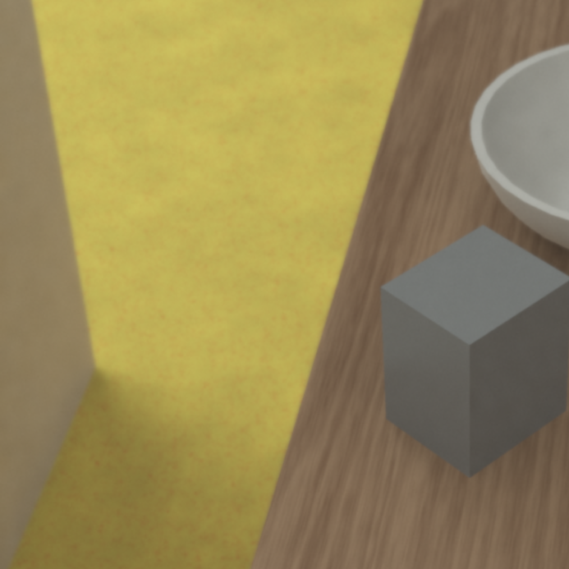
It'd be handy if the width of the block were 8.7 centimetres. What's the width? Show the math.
Depth ≈ 46.9 cm
Opposite edges: (383, 351), (568, 351)
Size in the image = 568 - 383 = 185 px
Focal length ≈ 1900 px
Real size = depth · size in the image / focal length = 46.9 · 185 / 1900 = 4.6 cm
